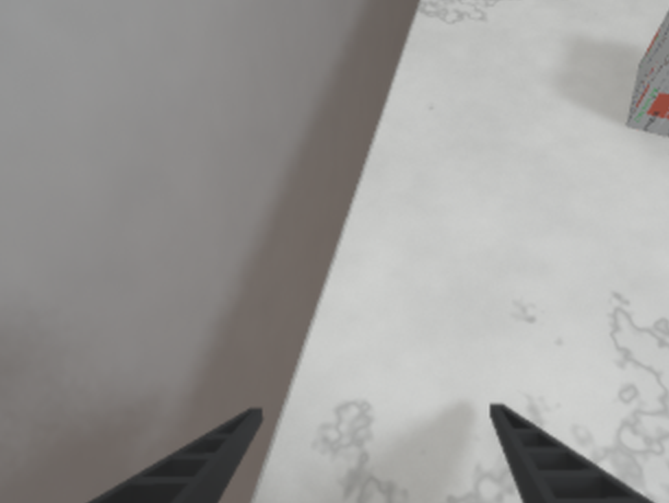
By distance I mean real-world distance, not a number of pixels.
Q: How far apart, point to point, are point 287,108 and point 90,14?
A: Straight line: 210 mm.
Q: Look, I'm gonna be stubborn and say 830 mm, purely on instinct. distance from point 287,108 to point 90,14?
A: About 210 mm, straight-line.
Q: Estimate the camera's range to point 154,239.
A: 259 mm or so.
